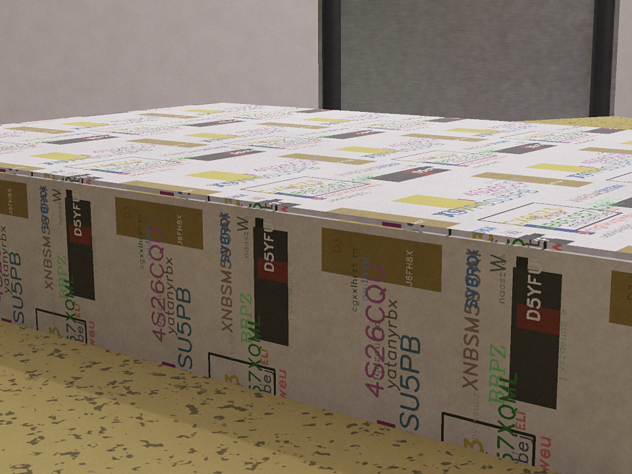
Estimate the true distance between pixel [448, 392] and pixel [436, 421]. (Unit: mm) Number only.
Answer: 6
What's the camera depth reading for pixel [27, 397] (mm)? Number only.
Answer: 192
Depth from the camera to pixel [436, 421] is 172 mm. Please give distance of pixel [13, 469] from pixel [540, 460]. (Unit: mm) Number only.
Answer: 79
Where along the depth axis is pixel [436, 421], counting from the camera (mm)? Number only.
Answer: 172
